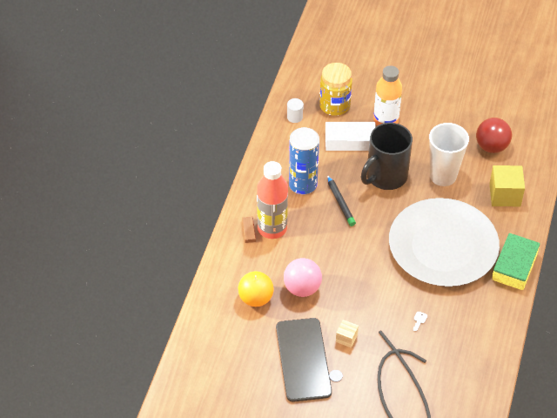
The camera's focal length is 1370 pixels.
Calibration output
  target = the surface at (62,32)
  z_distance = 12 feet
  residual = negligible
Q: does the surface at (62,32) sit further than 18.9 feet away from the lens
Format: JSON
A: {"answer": false}
